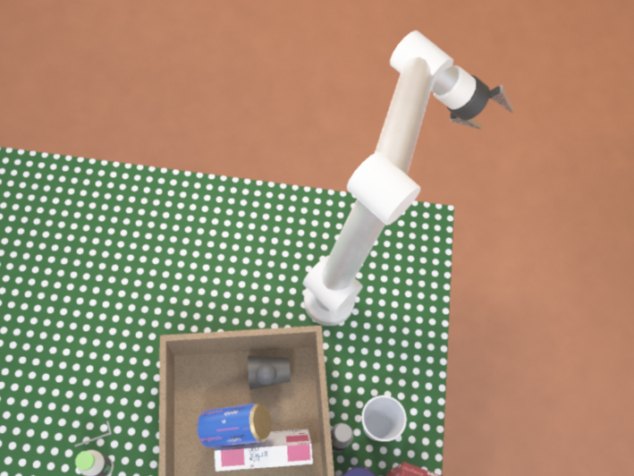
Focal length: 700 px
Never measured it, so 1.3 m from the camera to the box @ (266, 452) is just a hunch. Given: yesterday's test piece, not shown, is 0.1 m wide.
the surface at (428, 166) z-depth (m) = 2.4
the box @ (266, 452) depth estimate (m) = 1.2
